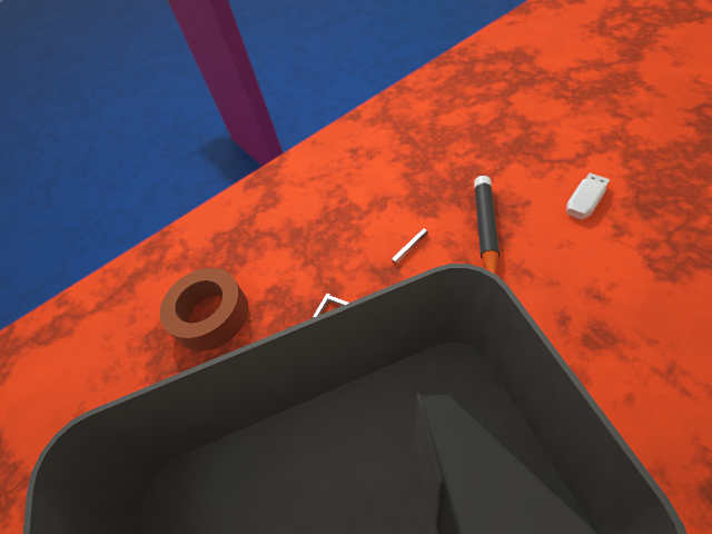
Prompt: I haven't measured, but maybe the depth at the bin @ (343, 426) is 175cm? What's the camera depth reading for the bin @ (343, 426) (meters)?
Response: 0.236 meters

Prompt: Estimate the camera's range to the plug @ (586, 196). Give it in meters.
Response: 0.295 meters

